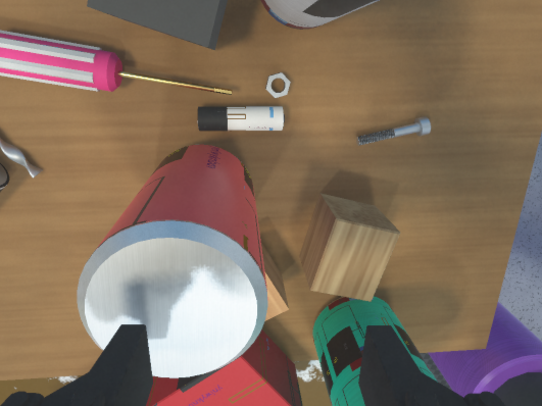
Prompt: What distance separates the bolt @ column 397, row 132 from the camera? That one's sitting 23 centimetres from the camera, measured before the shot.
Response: 23 centimetres.

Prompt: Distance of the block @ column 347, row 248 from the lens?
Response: 21.7 centimetres.

